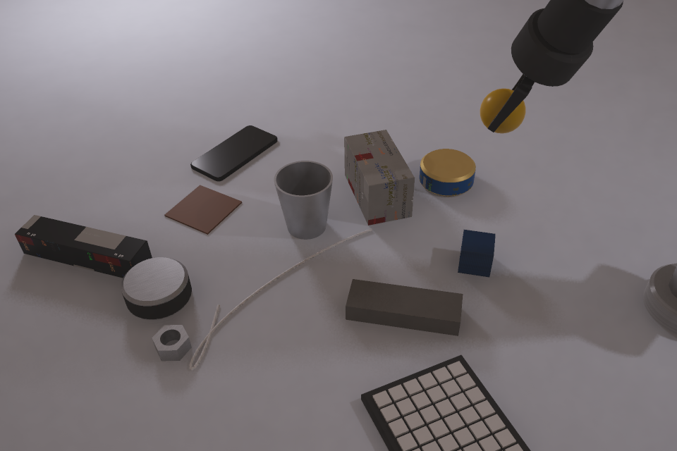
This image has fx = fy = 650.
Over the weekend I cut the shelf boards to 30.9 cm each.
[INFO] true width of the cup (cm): 7.1
